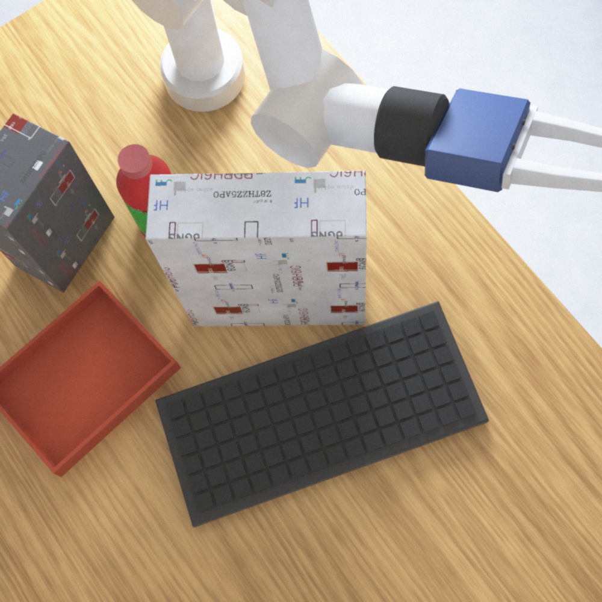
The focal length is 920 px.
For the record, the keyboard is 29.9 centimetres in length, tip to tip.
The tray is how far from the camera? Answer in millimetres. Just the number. 933
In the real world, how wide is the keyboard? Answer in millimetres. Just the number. 130
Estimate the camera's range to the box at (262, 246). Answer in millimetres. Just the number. 743
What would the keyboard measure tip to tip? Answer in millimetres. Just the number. 299
